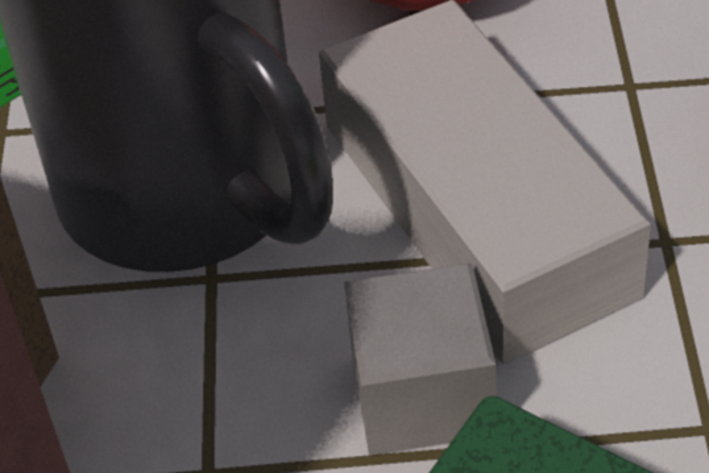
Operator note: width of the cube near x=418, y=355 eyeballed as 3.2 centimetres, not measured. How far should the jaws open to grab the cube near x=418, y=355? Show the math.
Distance: about 36.6 cm
Endpoints: (354, 368), (491, 347)
Apparent size = sqrt((491 - 354)^2 + (368 - 347)^2) = 139 px
Focal length: about 1640 px
Real size = distance * apparent size / focal length = 36.6 * 139 / 1640 = 3.1 cm
